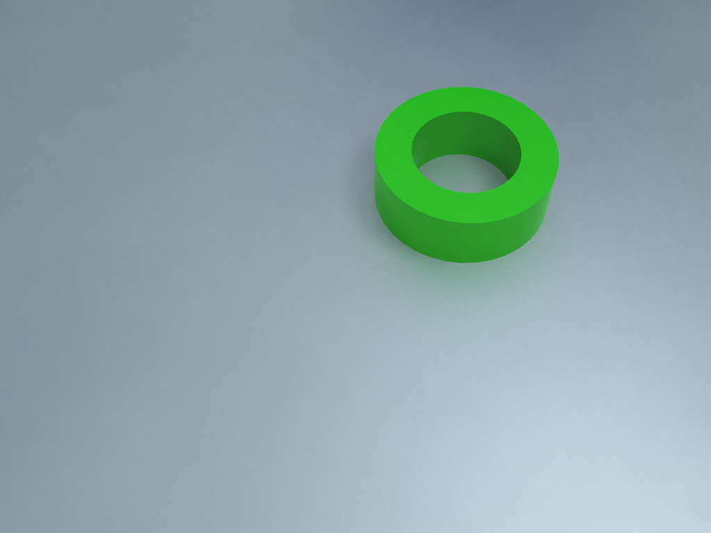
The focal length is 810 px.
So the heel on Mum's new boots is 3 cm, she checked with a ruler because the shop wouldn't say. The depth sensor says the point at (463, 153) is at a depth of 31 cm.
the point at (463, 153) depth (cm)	31
